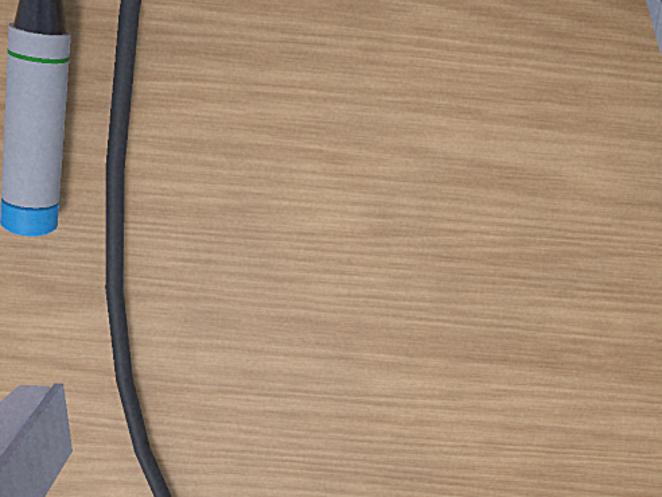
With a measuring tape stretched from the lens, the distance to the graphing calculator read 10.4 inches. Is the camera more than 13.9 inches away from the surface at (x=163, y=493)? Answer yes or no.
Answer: No.
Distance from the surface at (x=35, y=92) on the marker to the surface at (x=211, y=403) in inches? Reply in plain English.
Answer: About 4.6 inches, straight-line.
